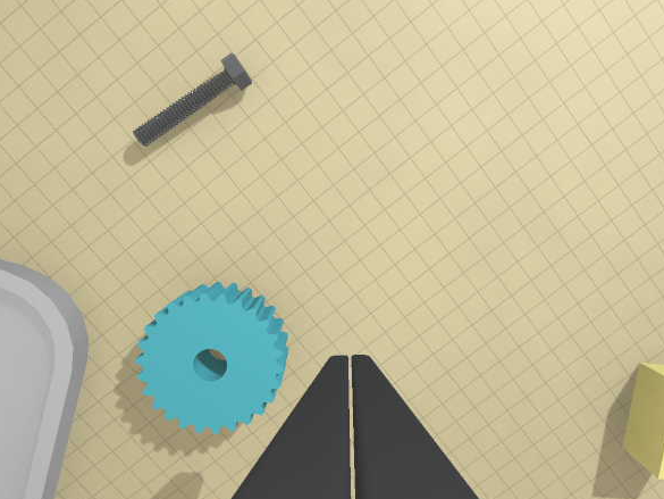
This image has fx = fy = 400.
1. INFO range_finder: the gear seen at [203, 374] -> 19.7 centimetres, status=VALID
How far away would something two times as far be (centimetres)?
39.4 centimetres.
